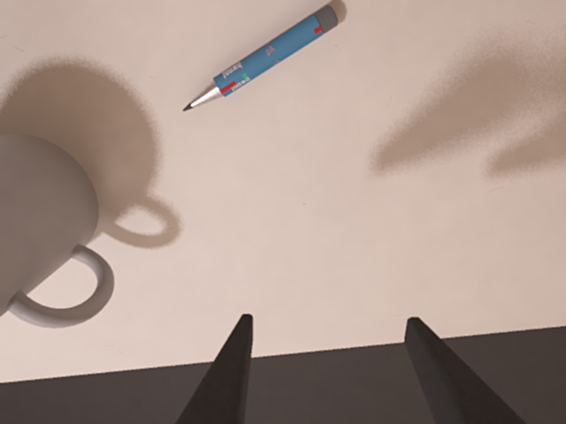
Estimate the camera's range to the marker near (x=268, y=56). Around 21.3 cm
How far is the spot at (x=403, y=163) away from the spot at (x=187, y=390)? Around 135.9 cm
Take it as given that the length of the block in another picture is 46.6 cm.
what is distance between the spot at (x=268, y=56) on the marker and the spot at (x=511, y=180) Around 17.4 cm
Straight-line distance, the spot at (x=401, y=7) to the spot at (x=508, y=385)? Around 150.5 cm
